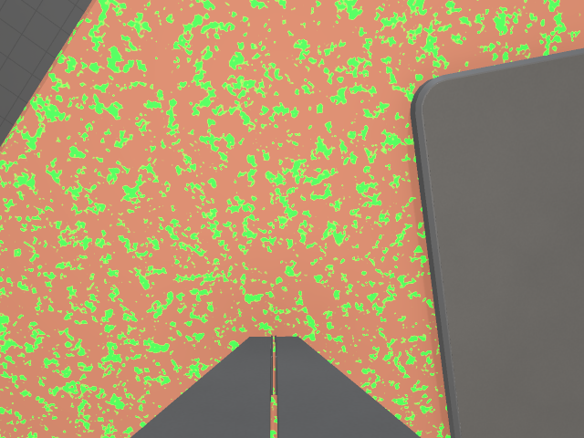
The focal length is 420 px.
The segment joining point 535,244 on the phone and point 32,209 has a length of 6.9 inches.
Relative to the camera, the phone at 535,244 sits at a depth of 5.9 inches.
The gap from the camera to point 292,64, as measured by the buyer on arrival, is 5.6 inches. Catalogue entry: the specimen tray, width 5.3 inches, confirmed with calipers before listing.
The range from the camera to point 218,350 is 6.3 inches.
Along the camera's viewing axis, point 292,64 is 5.6 inches out.
